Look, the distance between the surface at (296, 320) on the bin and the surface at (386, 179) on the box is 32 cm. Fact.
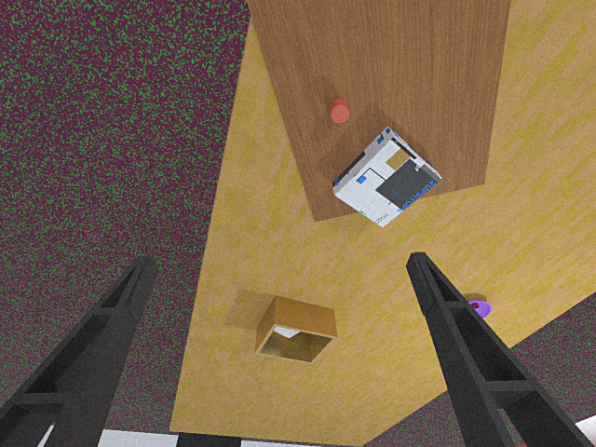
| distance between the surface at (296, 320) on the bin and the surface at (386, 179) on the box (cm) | 32 |
